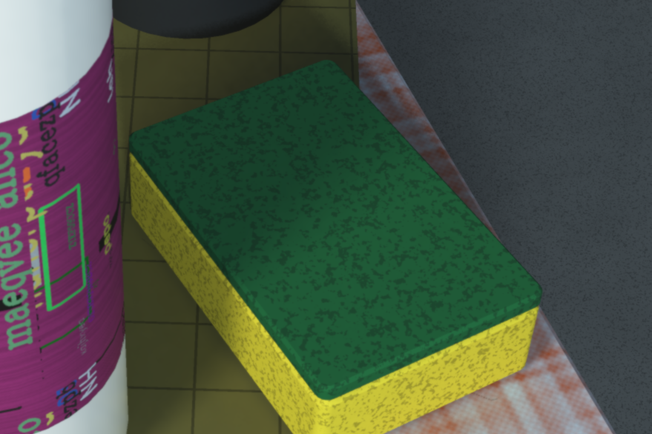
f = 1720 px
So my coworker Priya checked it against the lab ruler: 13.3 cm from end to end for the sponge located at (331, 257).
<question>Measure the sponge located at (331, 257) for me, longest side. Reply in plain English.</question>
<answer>The longest visible dimension of the sponge located at (331, 257) is 13.3 cm.</answer>
